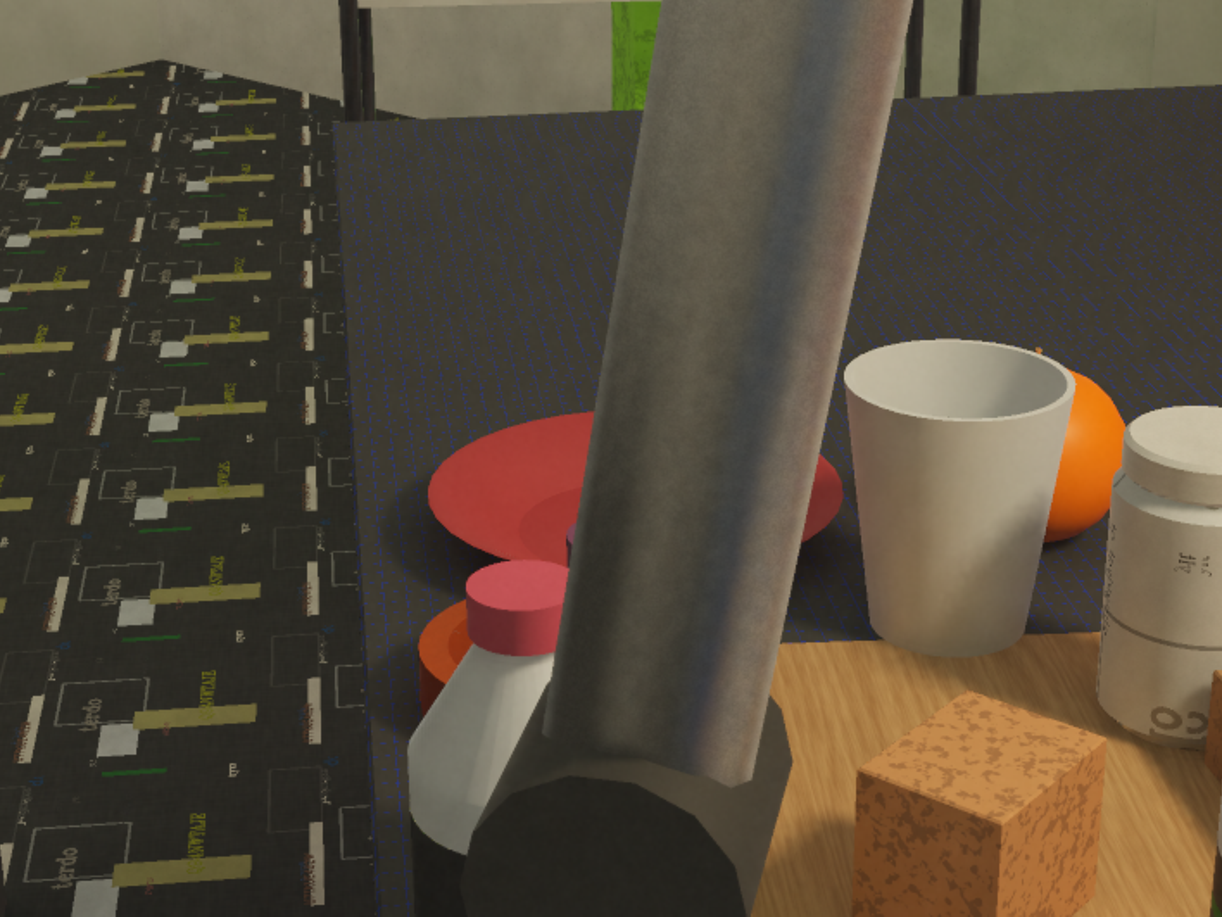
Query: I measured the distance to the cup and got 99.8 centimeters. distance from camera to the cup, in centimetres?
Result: 99.8
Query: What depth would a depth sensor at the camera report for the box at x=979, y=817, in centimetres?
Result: 79.1
